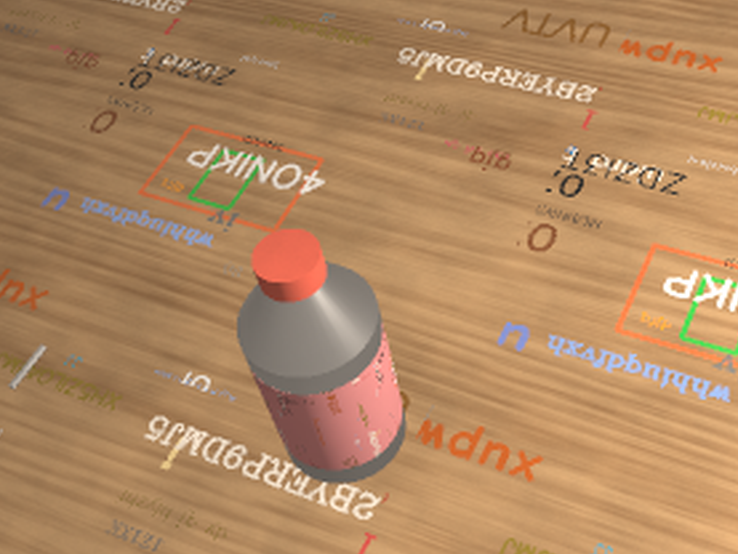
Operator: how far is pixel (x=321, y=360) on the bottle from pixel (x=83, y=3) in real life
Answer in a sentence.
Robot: Measured point to point, pixel (x=321, y=360) on the bottle and pixel (x=83, y=3) are 0.491 meters apart.
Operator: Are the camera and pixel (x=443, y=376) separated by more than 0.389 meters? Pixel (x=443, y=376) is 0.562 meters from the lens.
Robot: yep
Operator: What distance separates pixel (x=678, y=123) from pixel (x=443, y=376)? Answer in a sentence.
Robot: The distance from pixel (x=678, y=123) to pixel (x=443, y=376) is 0.234 meters.
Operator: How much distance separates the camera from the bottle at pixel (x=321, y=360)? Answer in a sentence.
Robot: The bottle at pixel (x=321, y=360) has a depth from the camera of 0.453 meters.
